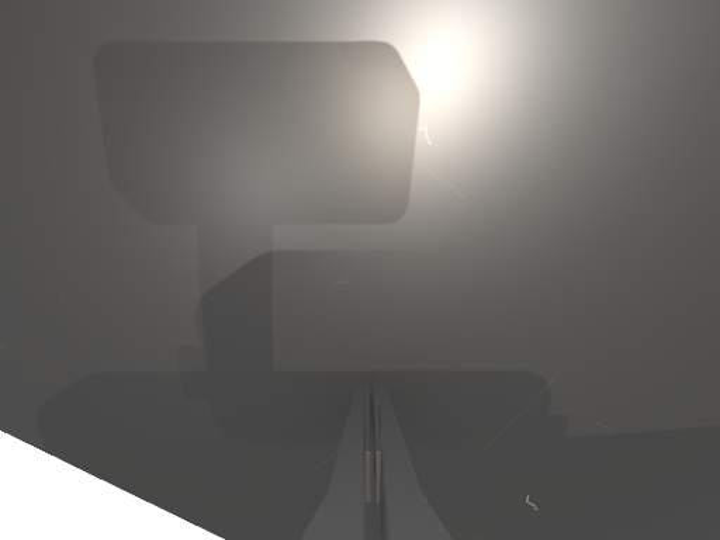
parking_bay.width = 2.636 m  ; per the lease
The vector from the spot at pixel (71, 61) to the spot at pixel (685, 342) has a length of 0.135 m.
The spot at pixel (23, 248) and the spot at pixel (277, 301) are 0.053 m apart.
